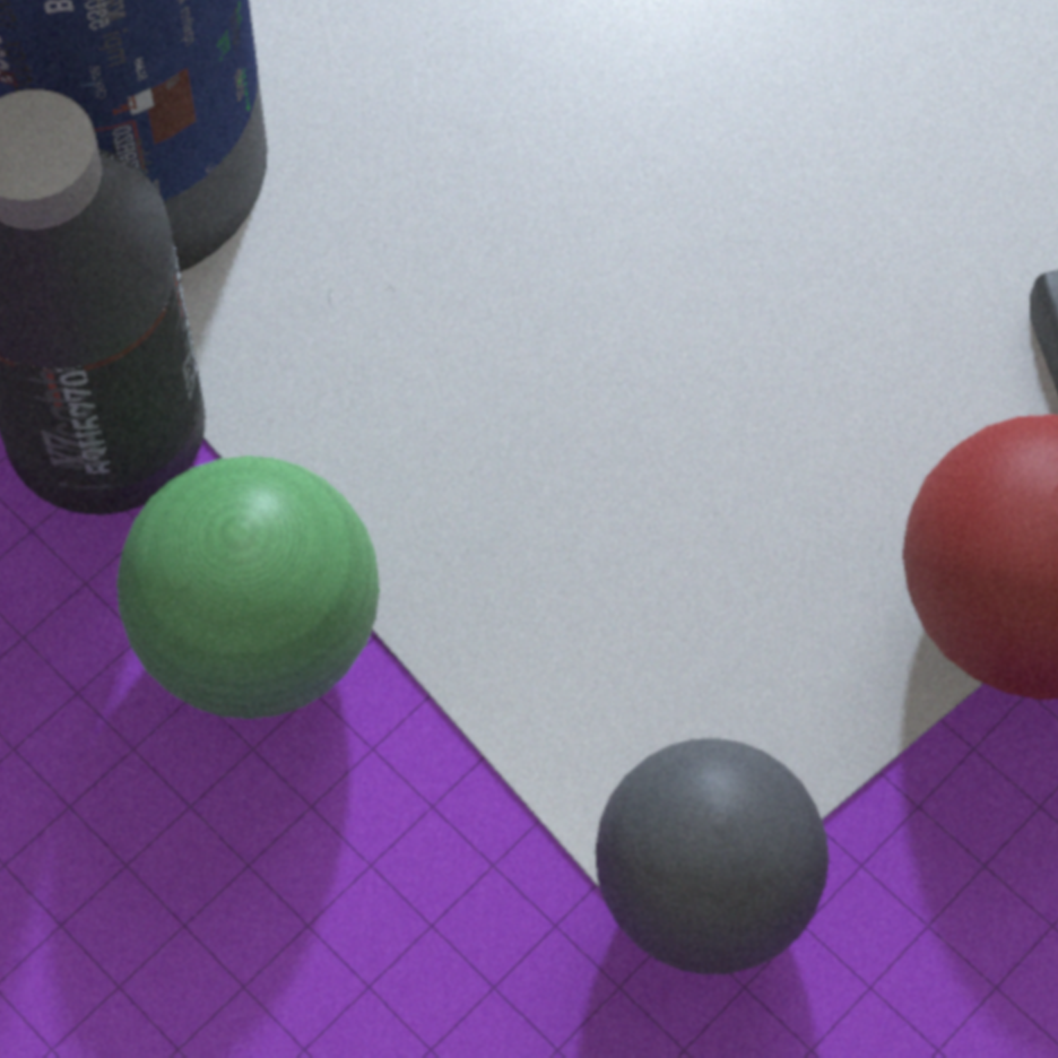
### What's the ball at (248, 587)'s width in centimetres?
roughly 6.4 centimeters

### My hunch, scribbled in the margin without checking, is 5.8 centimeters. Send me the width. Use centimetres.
roughly 6.4 centimeters

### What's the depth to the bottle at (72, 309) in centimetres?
roughly 64.9 centimeters

